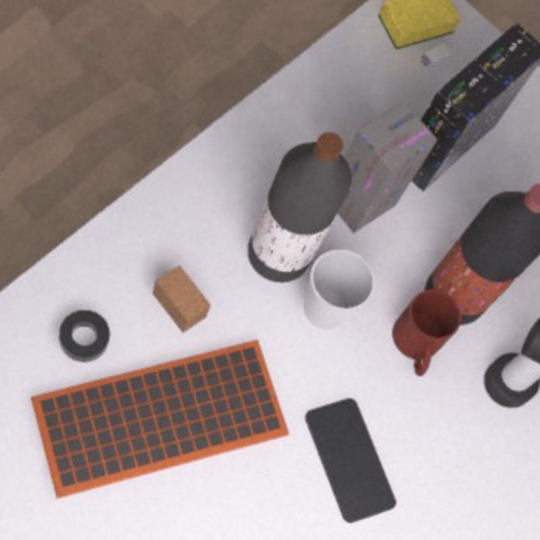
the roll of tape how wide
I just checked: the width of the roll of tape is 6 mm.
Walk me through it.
6 mm can't be right, so I'll go by the picture.
Distance from the camera ≈ 154.7 cm
Edges: (59, 336), (108, 336)
Span in the image = 108 − 59 = 49 px
Focal length ≈ 1220 px
True span = distance from the camera × span in the image ÷ focal length = 154.7 × 49 ÷ 1220 = 6.2 cm
